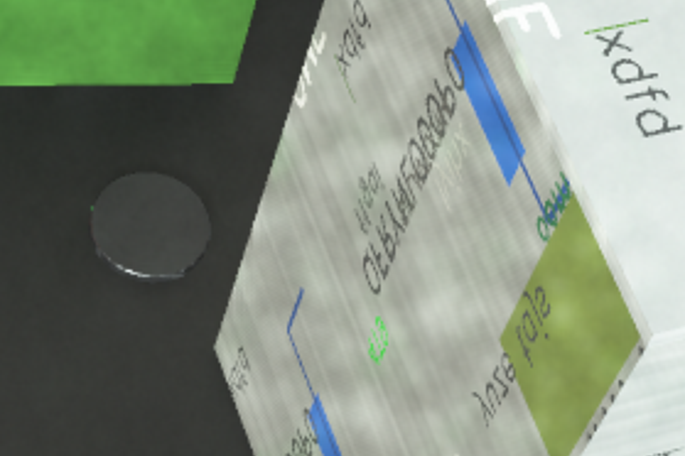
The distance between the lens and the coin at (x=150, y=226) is 384 mm.
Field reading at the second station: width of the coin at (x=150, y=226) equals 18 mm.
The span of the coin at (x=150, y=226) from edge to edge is 18 mm.
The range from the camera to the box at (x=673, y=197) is 253 mm.
